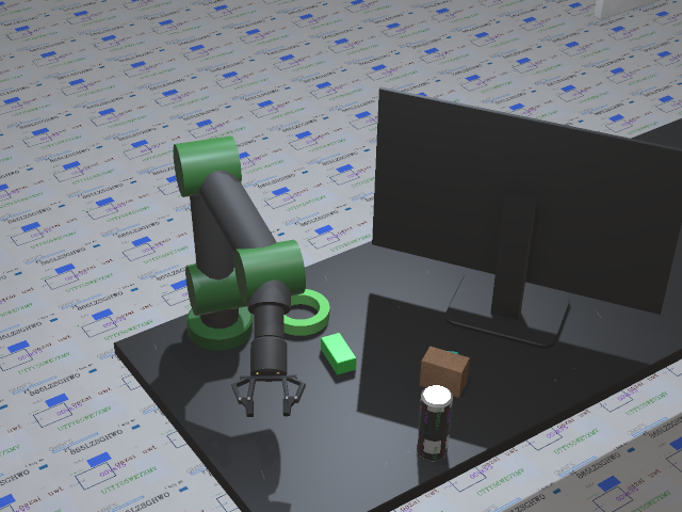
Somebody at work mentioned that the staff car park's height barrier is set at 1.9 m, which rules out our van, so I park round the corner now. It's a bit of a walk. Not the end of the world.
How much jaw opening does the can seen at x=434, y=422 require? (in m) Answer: 0.05 m
